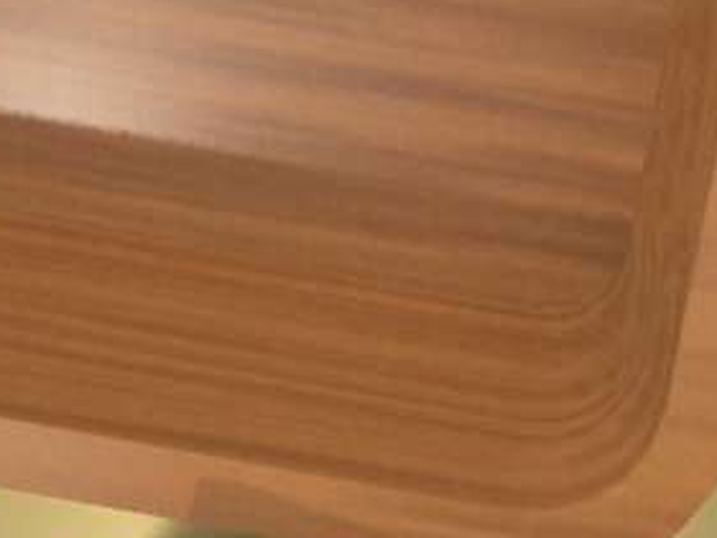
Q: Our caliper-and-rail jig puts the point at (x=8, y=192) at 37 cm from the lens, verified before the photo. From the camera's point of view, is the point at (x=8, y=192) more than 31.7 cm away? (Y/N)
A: Y
